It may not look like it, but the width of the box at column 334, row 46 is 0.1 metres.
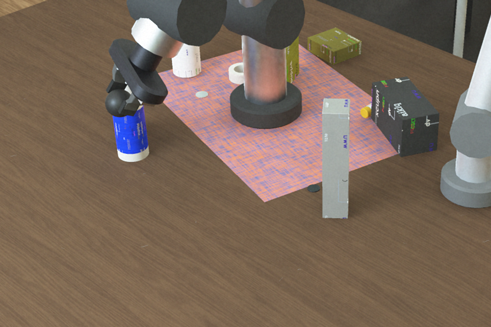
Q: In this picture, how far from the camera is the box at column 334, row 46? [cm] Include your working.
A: Physical span ~ 10.0 cm (your figure)
Endpoints: (313, 53), (356, 38)
Span in pixels = sqrt((356 - 313)**2 + (53 - 38)**2) = 46 px
Focal length ~ 1000 px
Distance from the camera = focal length * physical span / span in pixels = 1000 * 10.0 / 46 = 217.4 cm
